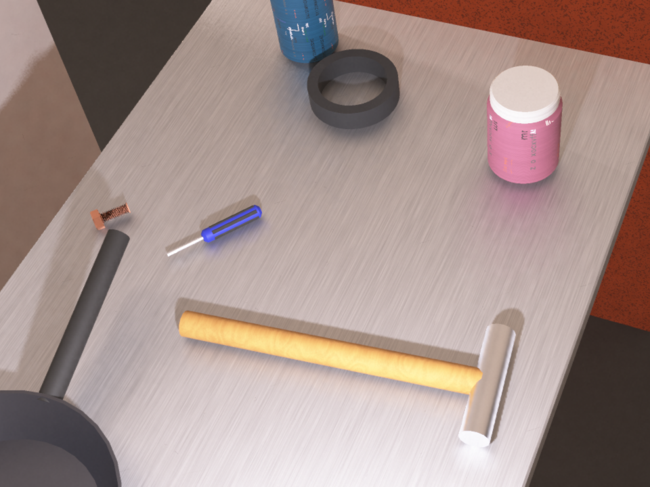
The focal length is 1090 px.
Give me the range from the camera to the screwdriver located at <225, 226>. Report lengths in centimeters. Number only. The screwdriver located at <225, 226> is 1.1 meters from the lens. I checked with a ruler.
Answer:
110
